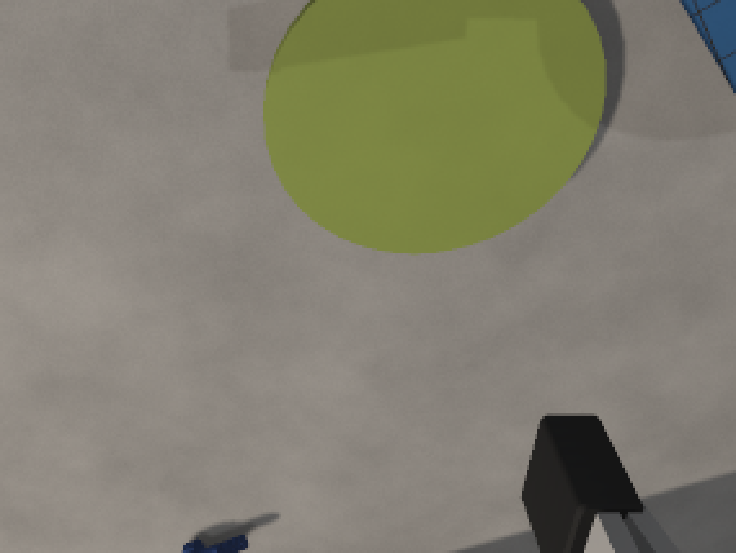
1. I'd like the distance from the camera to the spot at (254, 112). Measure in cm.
22.5 centimetres.
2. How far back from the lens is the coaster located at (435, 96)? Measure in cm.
Depth: 22.5 centimetres.
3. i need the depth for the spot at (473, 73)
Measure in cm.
About 22.2 centimetres from the camera.
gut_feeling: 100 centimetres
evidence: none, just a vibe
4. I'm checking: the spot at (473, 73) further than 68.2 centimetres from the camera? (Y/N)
N
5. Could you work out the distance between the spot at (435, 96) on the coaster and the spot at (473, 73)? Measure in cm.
1.2 centimetres or so.
